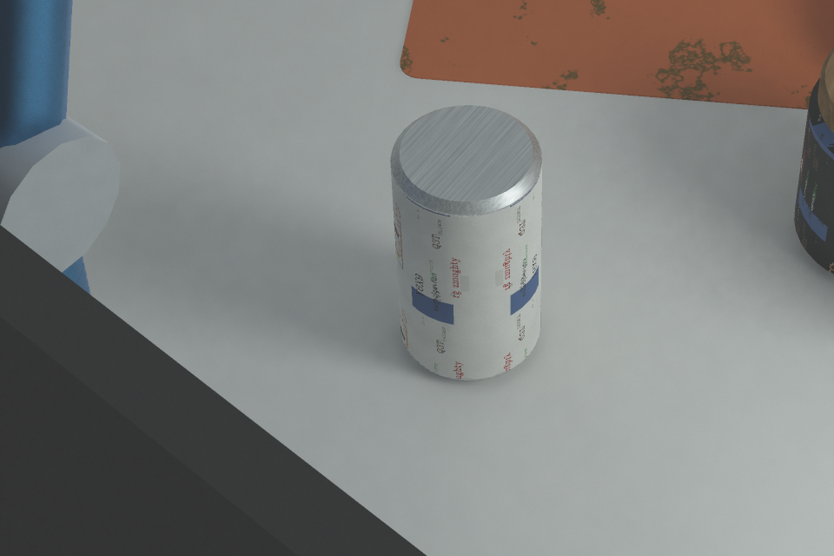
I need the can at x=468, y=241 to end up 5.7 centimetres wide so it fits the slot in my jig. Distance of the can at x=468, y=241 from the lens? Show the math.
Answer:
Physical size ≈ 6.4 cm
Endpoints: (395, 242), (540, 242)
Size in the image = 540 - 395 = 145 px
Focal length ≈ 2330 px
Depth = focal length * physical size / size in the image = 2330 * 6.4 / 145 = 102.8 cm
